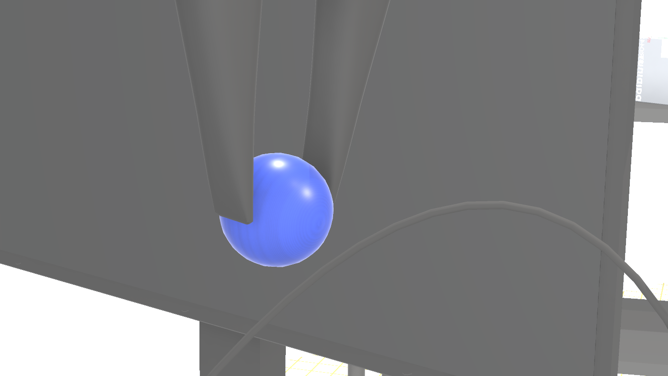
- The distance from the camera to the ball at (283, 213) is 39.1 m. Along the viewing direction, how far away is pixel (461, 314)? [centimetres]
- 63.8 centimetres
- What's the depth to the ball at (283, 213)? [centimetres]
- About 39.1 centimetres, going by the photo. Is 39.1 m a typo?
